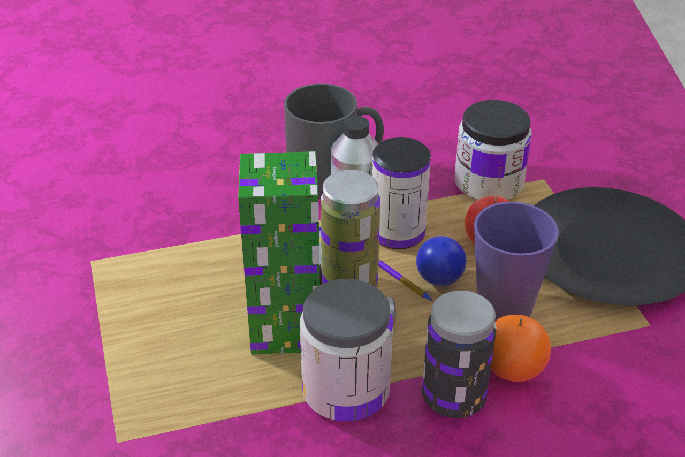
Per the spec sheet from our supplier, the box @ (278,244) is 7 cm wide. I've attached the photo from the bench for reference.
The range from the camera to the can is 108.4 cm.
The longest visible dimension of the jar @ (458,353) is 12.4 cm.
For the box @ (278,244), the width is 7 cm.
